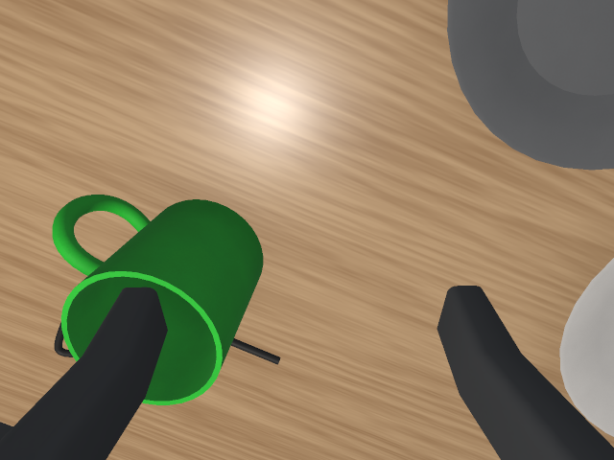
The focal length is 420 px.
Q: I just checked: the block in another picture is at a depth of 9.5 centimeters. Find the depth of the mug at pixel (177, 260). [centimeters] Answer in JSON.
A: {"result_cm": 21.3}
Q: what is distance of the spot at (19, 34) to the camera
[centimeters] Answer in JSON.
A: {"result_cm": 25.3}
